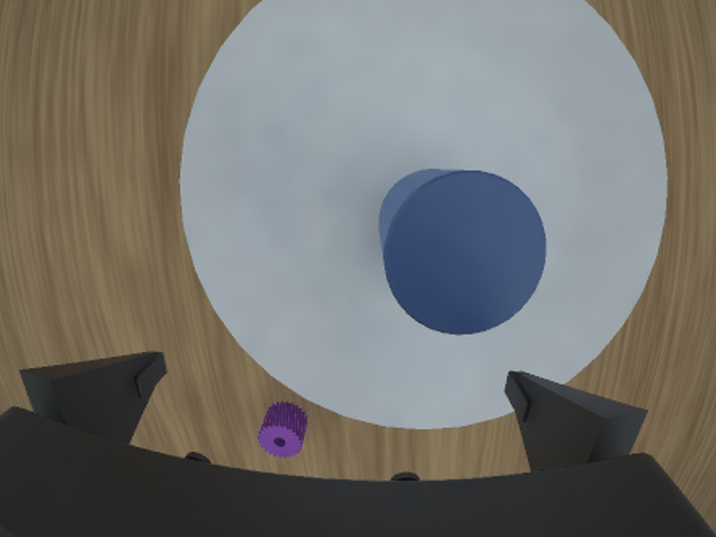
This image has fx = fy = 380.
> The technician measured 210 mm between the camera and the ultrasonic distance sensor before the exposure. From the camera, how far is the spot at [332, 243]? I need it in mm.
Looks like 173 mm.
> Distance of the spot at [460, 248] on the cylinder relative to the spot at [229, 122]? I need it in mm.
112 mm
